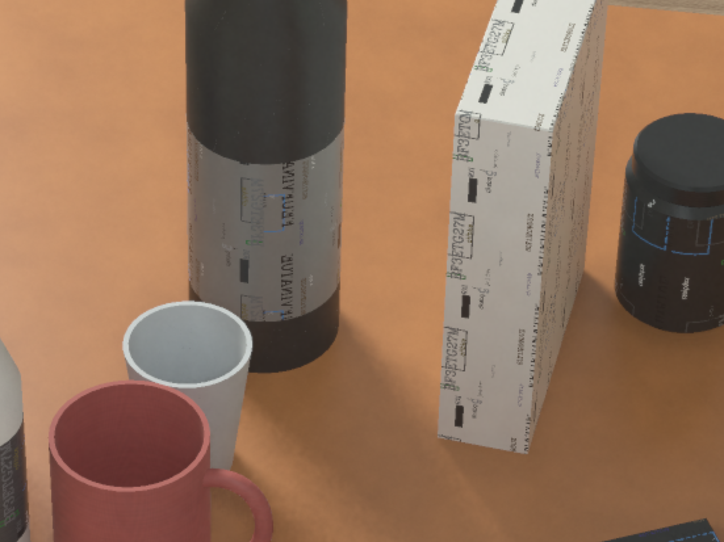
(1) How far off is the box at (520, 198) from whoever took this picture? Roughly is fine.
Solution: Roughly 1.8 m
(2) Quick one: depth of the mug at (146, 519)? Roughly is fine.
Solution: Roughly 1.7 m
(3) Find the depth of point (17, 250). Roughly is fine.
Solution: Roughly 2 m
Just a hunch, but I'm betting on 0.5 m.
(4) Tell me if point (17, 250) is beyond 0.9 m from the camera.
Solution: Yes
